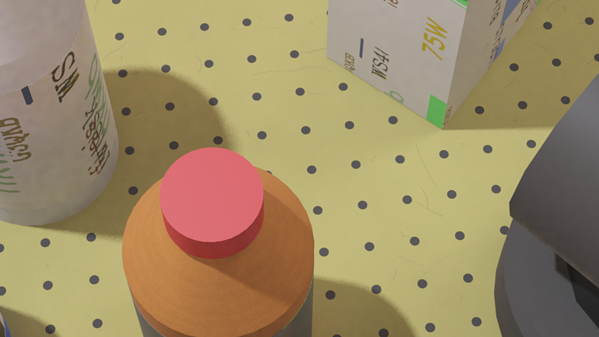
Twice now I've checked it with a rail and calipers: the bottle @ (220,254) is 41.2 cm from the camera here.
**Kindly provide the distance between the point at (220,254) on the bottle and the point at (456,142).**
17.7 cm.

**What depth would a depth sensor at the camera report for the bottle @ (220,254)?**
41.2 cm.

